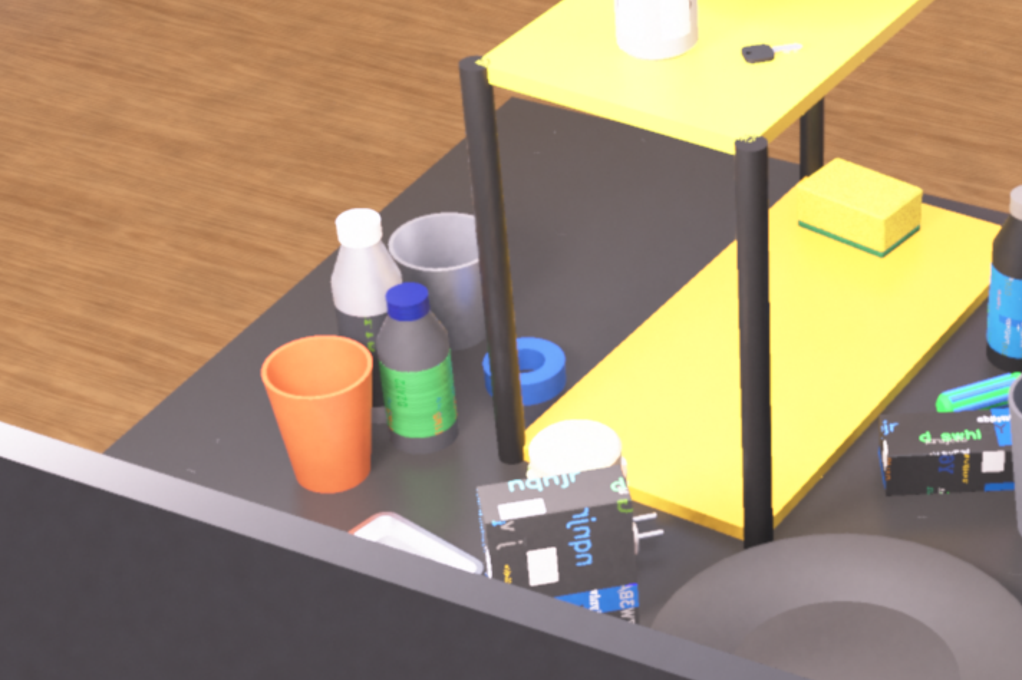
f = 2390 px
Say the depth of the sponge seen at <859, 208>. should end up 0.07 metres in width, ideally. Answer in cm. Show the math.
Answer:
Real span: about 6.5 cm
Opposite edges: (845, 244), (872, 171)
Span in pixels = sqrt((872 - 845)^2 + (244 - 171)^2) = 78 px
Depth = focal length * real span / span in pixels = 2390 * 6.5 / 78 = 199.2 cm
